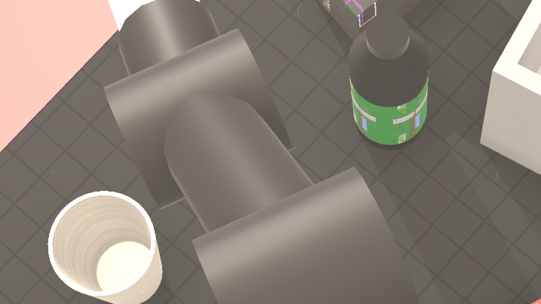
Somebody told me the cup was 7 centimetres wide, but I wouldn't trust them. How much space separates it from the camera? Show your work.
Real span ≈ 8.4 cm
Edges: (52, 227), (161, 263)
Apparent span = √((161 − 52)² + (263 − 227)²) = 115 px
Focal length ≈ 1430 px
Depth = focal length × real span / apparent span = 1430 × 8.4 / 115 = 104.5 cm
